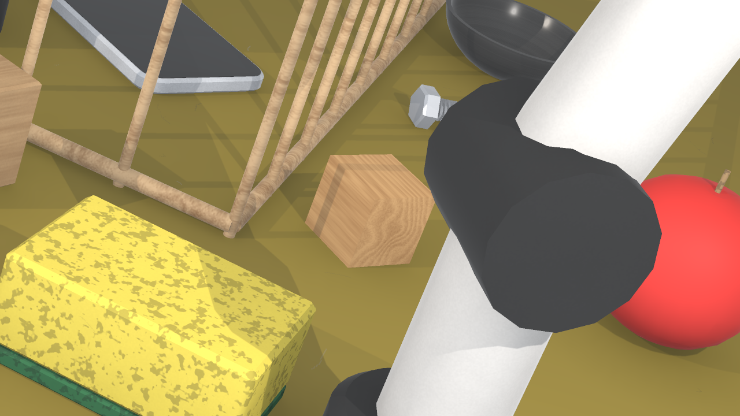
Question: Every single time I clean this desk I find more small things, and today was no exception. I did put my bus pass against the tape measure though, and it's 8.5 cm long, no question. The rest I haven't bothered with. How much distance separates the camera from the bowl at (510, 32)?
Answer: 91.5 cm.

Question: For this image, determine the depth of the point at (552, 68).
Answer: 42.8 cm.

